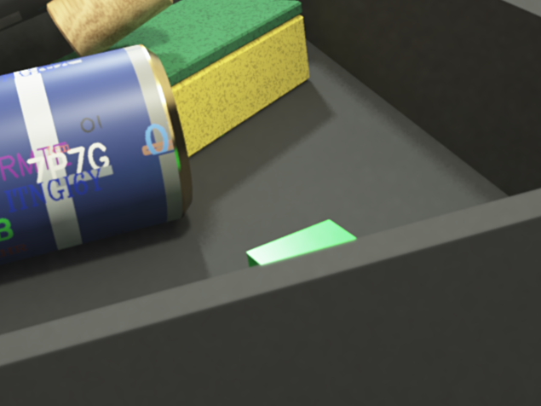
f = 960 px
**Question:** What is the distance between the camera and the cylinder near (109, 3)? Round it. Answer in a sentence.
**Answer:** The camera is 40 centimetres from the cylinder near (109, 3).

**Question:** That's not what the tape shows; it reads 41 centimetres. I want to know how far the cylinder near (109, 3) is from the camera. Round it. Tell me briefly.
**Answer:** 41 centimetres from the camera.

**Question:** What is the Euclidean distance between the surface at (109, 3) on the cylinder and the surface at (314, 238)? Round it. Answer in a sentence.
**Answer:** It comes to 17 centimetres.

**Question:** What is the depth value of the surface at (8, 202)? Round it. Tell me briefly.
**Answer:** 32 centimetres.

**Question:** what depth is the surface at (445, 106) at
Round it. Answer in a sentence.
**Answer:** It's 39 centimetres away.

